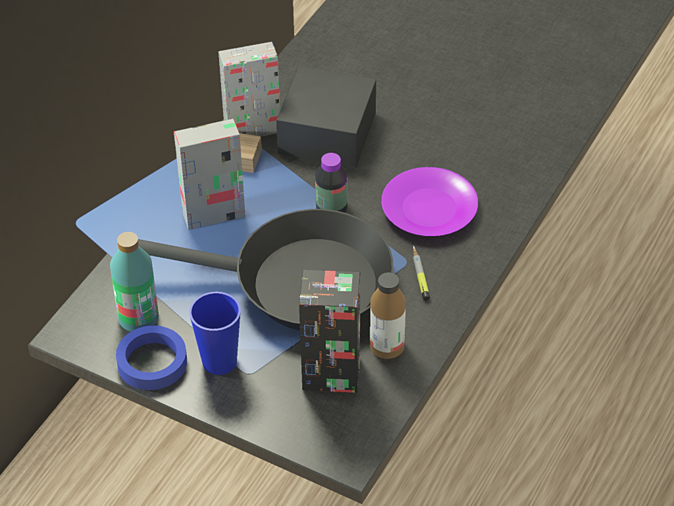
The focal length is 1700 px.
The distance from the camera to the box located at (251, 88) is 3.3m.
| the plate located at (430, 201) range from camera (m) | 3.27 |
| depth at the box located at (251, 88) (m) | 3.3 |
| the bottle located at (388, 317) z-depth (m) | 2.93 |
